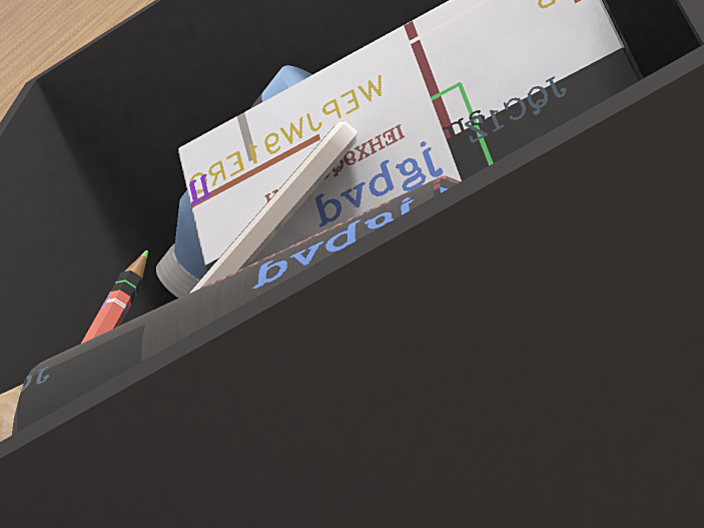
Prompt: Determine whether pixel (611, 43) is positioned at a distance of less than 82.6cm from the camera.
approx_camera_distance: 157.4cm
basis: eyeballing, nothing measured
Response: yep

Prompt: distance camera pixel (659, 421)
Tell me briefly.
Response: The scene depth at pixel (659, 421) is 32.9cm.

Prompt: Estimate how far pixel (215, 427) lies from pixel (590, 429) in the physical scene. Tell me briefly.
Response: Between pixel (590, 429) and pixel (215, 427), the distance is 8.5cm.

